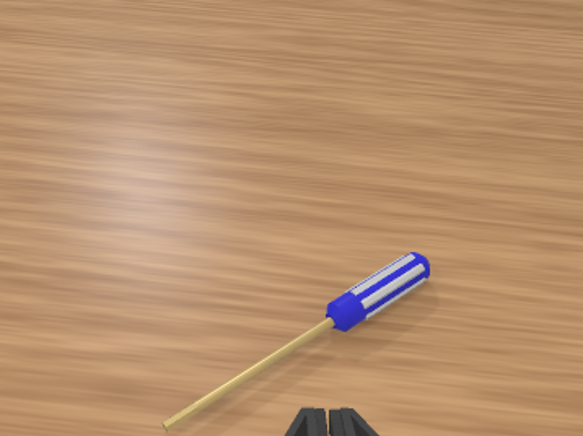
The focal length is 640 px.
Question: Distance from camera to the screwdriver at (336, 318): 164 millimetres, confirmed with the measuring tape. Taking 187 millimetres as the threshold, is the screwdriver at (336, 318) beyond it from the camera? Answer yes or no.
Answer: no

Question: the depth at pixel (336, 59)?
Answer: The depth of pixel (336, 59) is 258 millimetres.

